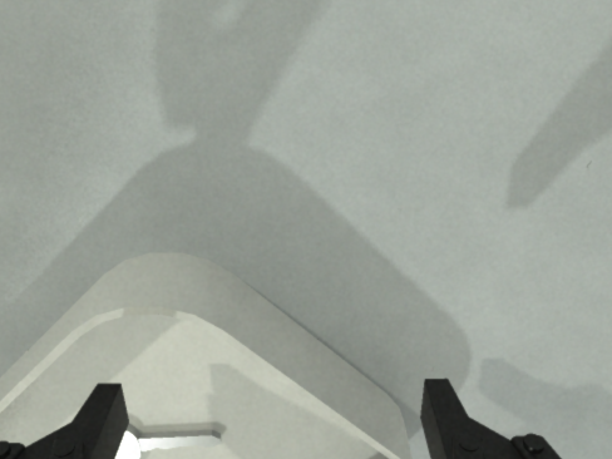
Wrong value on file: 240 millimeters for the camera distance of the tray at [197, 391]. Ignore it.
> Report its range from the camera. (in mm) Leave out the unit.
194
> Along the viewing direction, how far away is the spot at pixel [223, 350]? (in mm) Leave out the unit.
185
